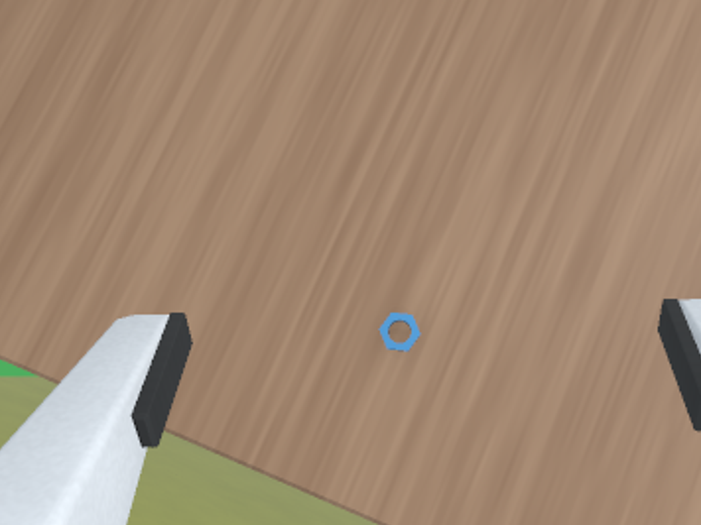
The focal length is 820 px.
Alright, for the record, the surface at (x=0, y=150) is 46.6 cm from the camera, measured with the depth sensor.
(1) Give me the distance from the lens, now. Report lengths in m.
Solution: That's 0.466 m.
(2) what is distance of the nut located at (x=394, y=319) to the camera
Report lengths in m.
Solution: 0.429 m.
